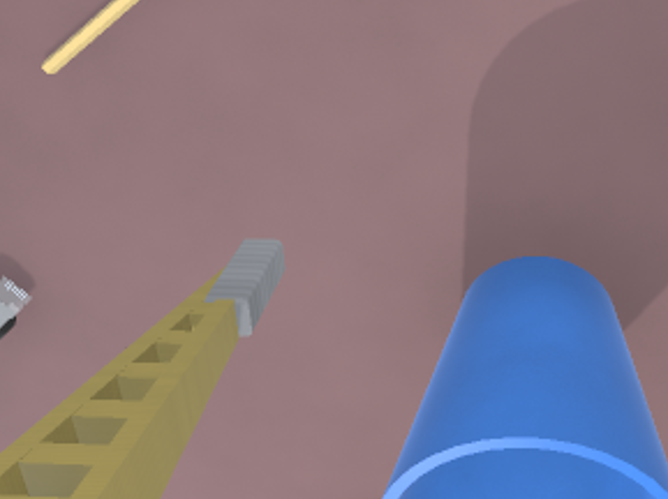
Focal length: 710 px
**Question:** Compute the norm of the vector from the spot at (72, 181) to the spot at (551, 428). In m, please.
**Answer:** 0.174 metres.

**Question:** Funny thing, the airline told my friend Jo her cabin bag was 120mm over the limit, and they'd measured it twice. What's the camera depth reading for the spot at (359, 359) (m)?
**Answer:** 0.262 metres.

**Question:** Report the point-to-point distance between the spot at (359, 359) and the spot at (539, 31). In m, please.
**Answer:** 0.135 metres.

